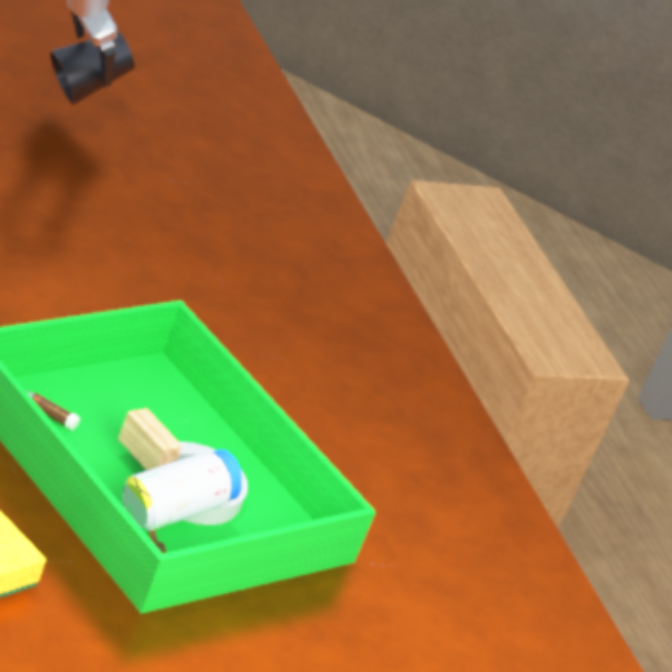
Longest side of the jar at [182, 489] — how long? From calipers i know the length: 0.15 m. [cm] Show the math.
True size = 15.0 cm (given)
No estimate is needed, so the answer is 15.0 cm.
